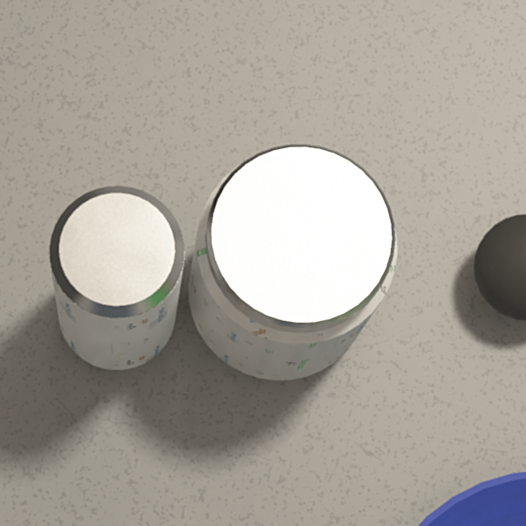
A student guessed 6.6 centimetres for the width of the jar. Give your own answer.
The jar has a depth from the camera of 77.2 centimetres.
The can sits 75.6 centimetres from the camera.
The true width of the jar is 8 centimetres.
